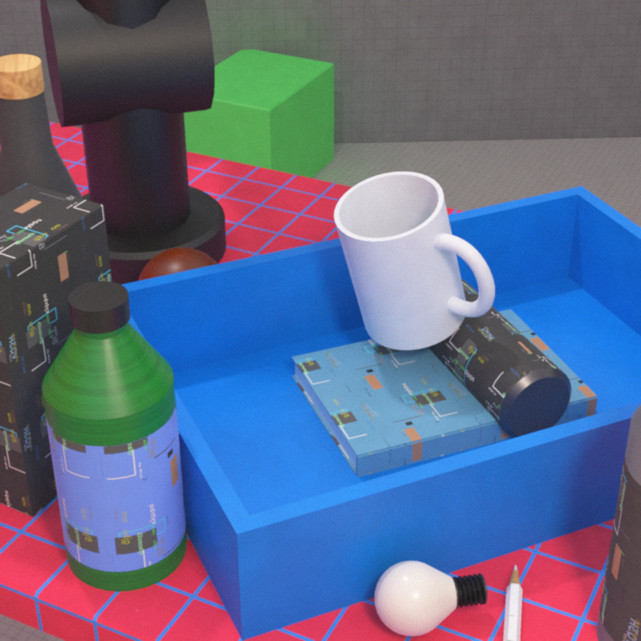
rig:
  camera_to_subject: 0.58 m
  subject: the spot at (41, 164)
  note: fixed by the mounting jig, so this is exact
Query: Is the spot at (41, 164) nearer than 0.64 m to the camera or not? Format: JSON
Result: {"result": true}
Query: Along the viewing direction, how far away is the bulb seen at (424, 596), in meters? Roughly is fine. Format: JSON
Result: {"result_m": 0.49}
